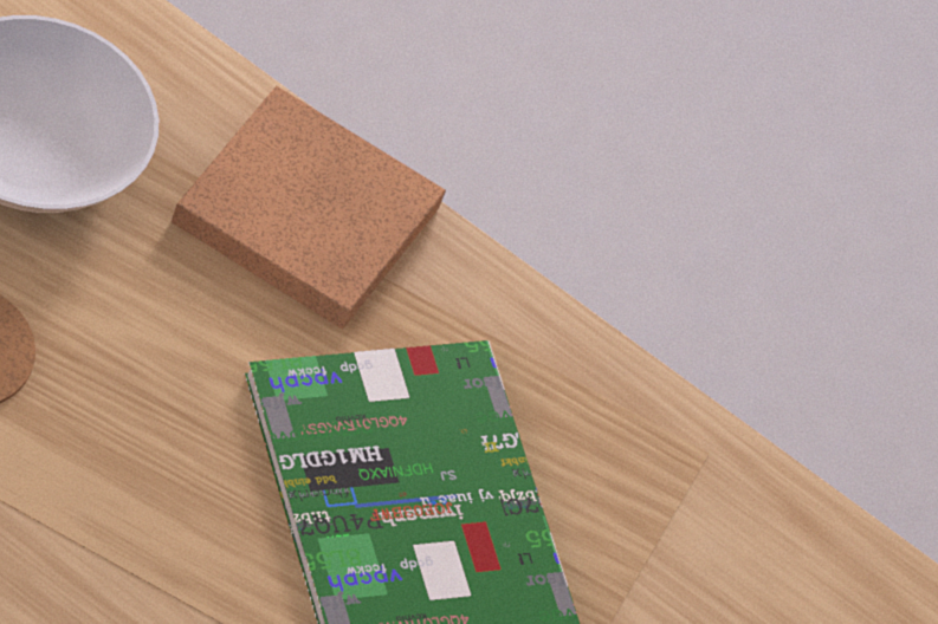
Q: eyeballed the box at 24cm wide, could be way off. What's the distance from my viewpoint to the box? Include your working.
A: Actual size ≈ 13.4 cm
Edges: (220, 151), (396, 261)
Apparent size = sqrt((396 - 220)^2 + (261 - 151)^2) = 208 px
Focal length ≈ 5630 px
Depth = focal length * actual size / apparent size = 5630 * 13.4 / 208 = 362.7 cm
